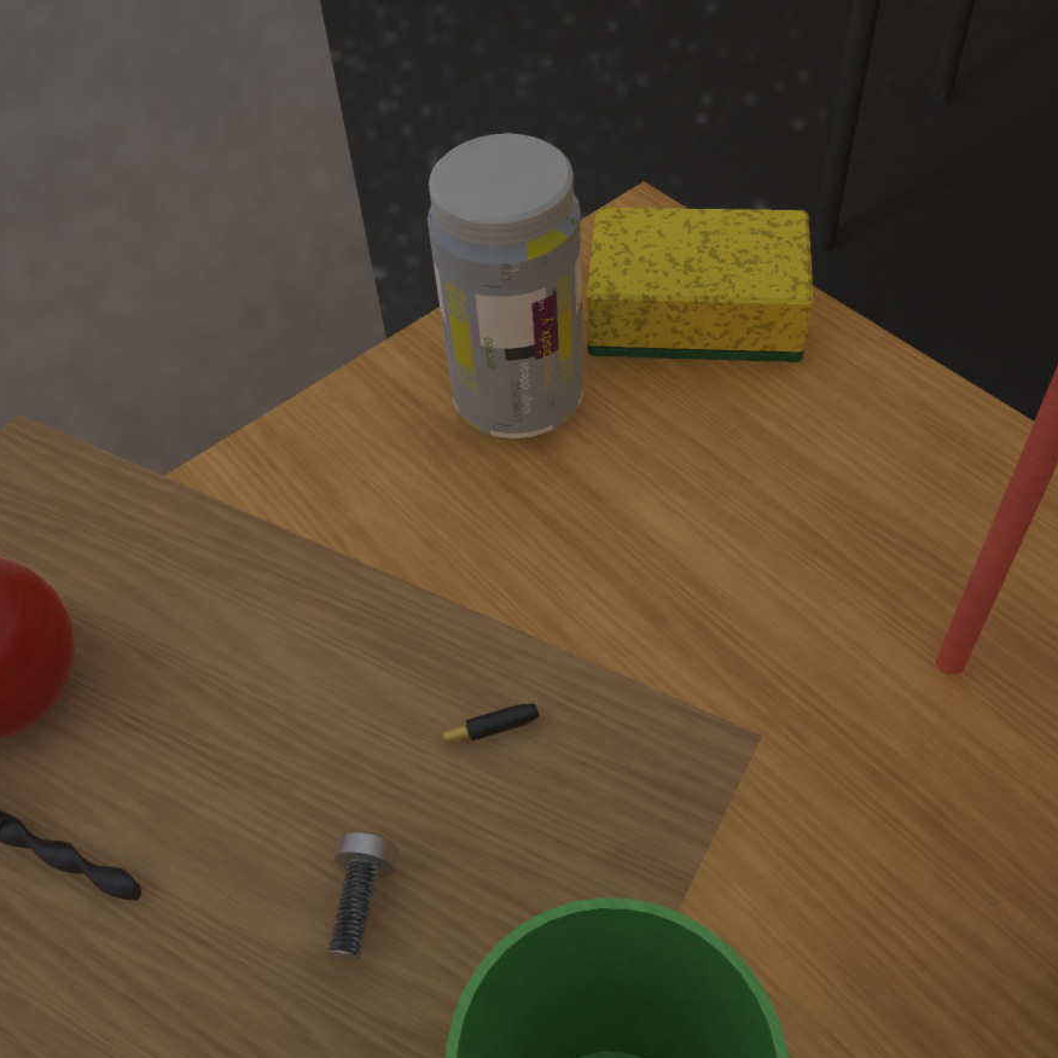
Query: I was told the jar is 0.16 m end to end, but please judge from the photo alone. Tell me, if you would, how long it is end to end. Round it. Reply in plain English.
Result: It's 0.14 m long.
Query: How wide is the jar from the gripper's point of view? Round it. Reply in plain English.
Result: 0.06 m
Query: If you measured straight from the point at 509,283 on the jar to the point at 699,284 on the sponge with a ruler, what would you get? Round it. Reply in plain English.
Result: About 0.12 m, straight-line.
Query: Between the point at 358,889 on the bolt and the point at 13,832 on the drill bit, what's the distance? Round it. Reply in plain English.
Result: Estimated: 0.14 m.
